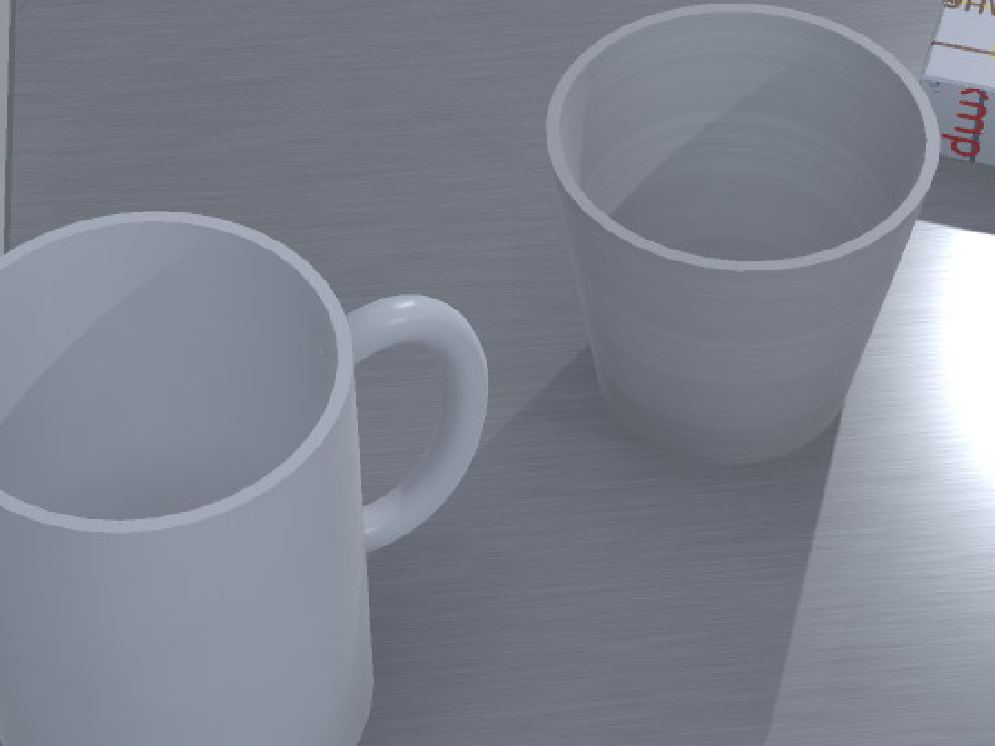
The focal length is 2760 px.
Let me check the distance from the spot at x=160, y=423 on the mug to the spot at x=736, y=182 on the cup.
16.2 centimeters.

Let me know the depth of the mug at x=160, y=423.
62.1 centimeters.

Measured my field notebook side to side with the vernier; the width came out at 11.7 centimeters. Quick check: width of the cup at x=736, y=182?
8.3 centimeters.

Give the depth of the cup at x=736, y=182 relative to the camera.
68.7 centimeters.

